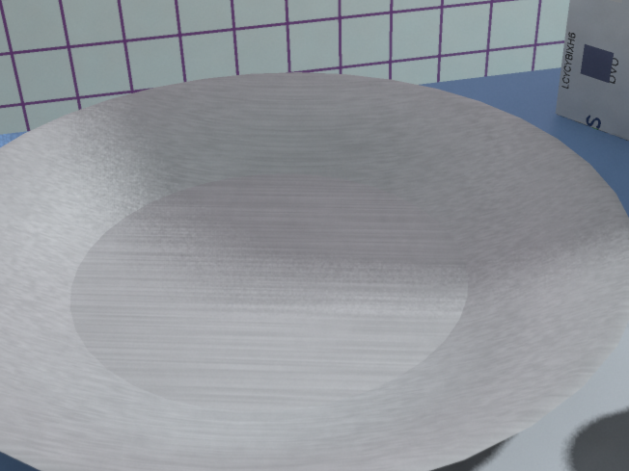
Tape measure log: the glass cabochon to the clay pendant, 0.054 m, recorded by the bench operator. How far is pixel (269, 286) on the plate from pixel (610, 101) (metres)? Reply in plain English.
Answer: Somewhere around 0.154 m.
